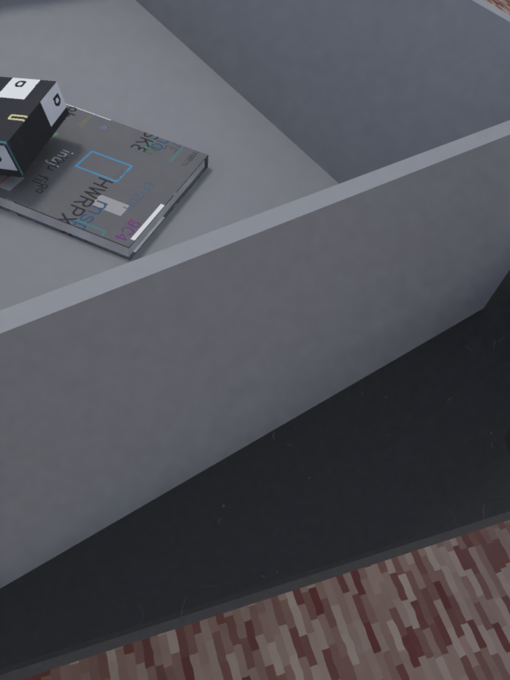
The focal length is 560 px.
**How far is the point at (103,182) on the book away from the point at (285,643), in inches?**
37.3 inches.

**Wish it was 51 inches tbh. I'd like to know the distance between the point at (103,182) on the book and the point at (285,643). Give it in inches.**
37.3 inches.

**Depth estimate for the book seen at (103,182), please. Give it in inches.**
16.6 inches.

